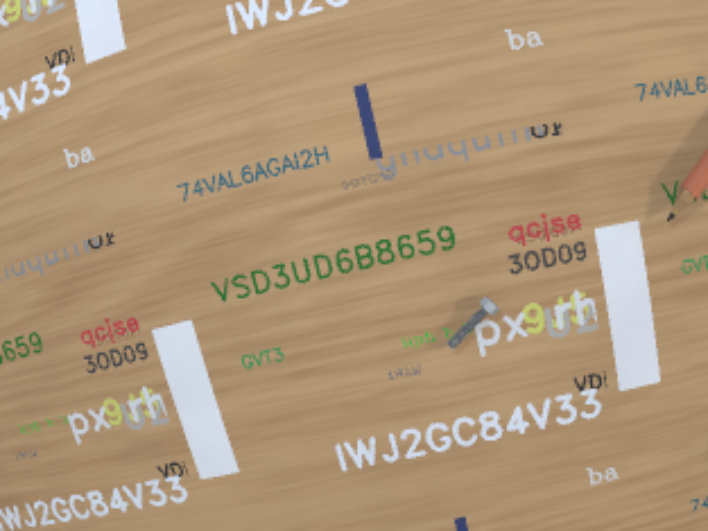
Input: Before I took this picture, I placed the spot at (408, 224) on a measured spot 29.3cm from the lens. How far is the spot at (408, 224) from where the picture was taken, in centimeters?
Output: 29.3cm
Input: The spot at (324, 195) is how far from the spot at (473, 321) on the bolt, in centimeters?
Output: Approximately 8.4cm
